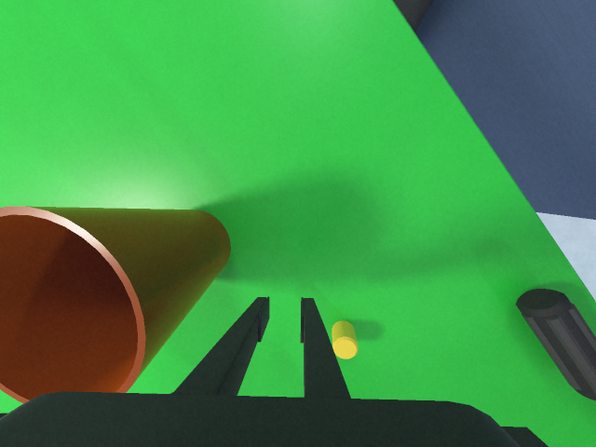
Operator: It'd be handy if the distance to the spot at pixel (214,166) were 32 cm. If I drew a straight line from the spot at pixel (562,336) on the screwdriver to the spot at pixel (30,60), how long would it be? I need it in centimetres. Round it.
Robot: 43 cm
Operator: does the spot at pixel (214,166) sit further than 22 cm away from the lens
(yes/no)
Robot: no
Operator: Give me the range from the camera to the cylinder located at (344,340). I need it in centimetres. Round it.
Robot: 17 cm
